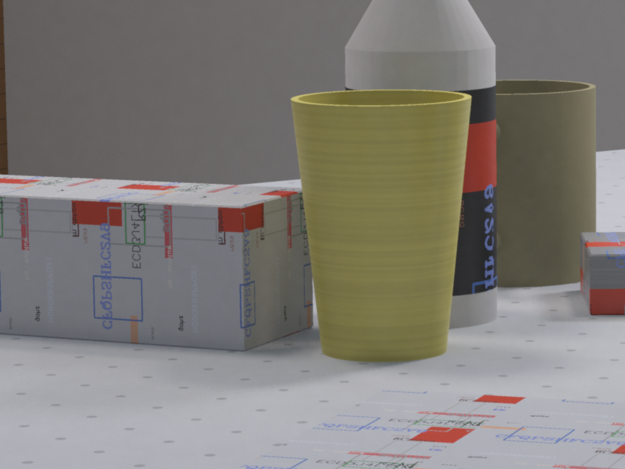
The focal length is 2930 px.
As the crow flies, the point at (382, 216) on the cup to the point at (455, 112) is 0.055 m.
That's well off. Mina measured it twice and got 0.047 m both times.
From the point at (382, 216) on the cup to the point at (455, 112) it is 0.047 m.
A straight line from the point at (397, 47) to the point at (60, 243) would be 0.152 m long.
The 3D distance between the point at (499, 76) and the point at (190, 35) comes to 0.567 m.
